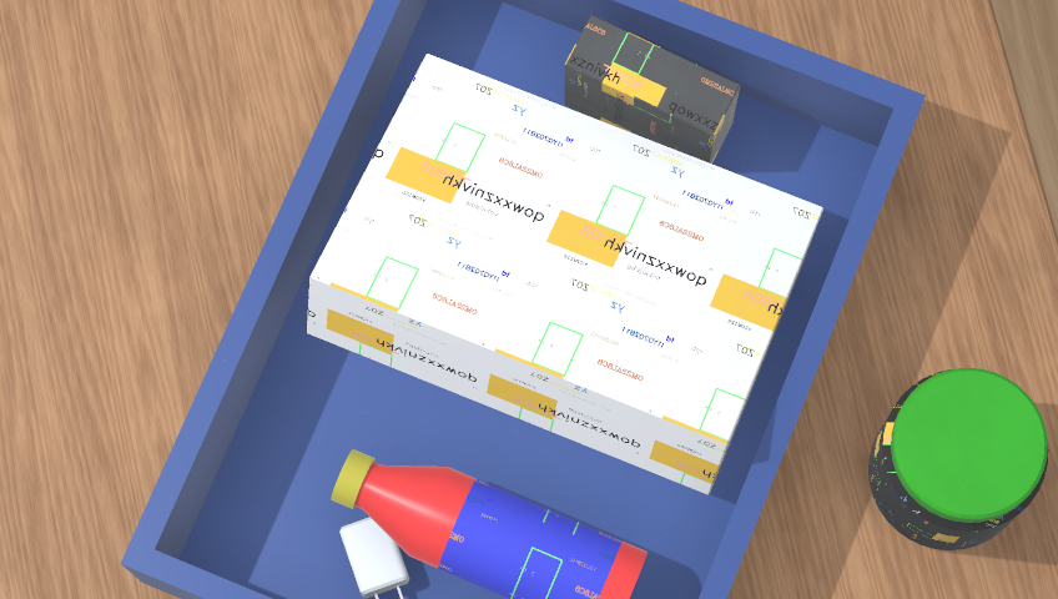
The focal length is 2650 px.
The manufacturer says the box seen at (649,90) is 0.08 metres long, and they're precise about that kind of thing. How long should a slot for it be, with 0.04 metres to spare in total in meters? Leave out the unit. 0.12
